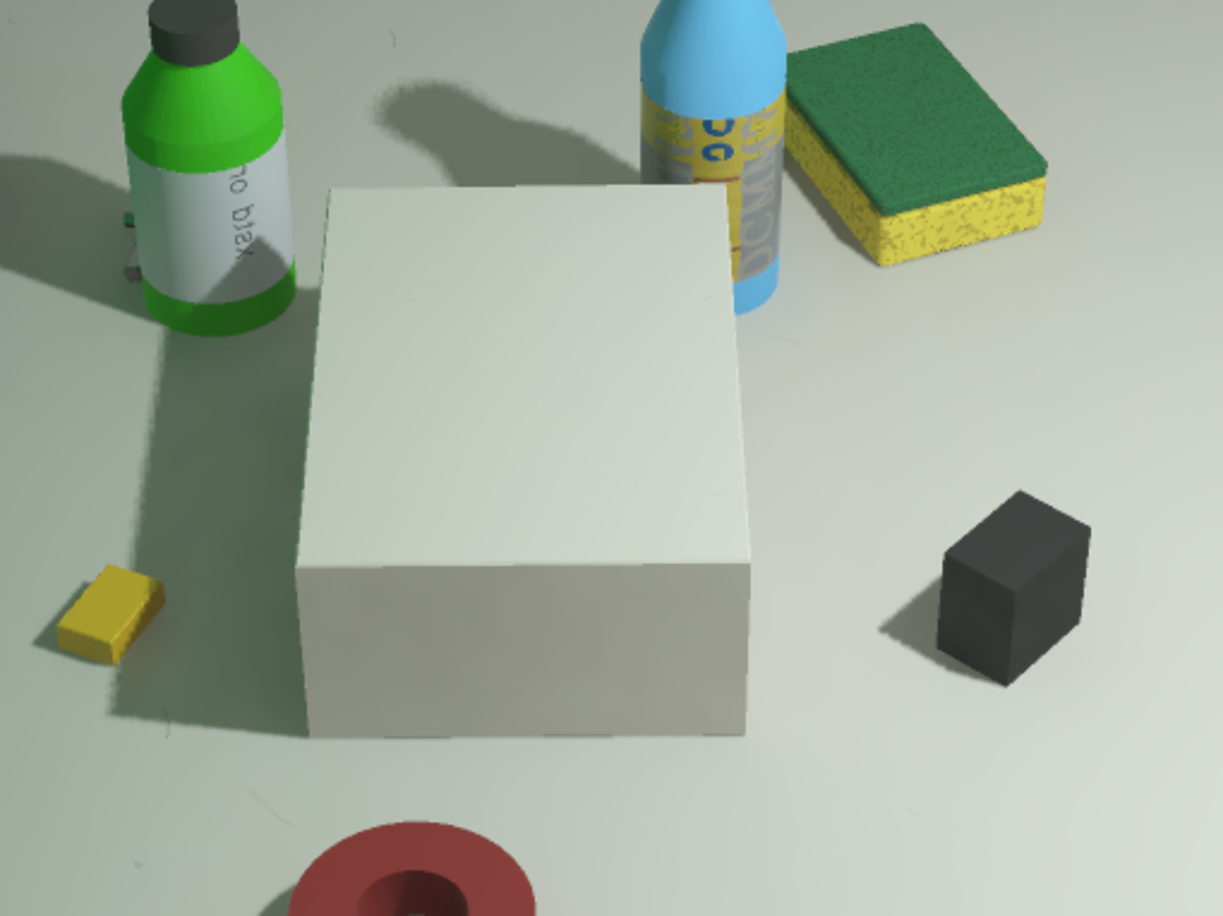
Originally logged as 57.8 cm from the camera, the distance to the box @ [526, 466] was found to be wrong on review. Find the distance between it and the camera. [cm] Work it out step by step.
True span ≈ 13.2 cm
Opposite edges: (305, 460), (742, 460)
Span in the image = 742 - 305 = 437 px
Focal length ≈ 3320 px
Distance = focal length × true span / span in the image = 3320 × 13.2 / 437 = 100.3 cm
